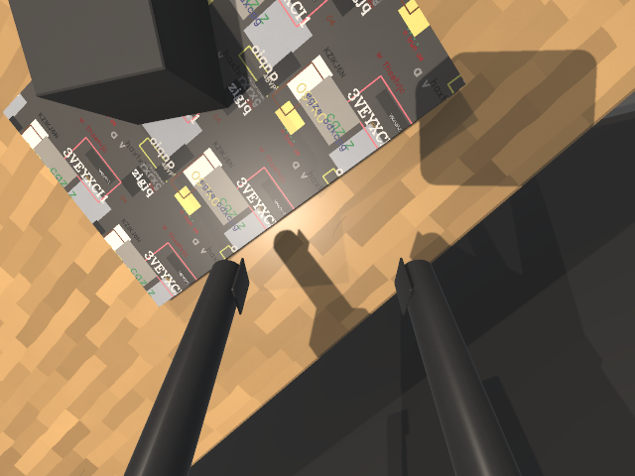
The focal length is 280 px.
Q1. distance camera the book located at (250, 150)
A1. 14 centimetres

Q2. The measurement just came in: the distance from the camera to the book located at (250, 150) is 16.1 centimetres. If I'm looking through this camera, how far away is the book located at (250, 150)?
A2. 16.1 centimetres

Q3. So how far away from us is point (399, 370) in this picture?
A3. 27.7 centimetres

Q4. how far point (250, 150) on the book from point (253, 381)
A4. 15.9 centimetres

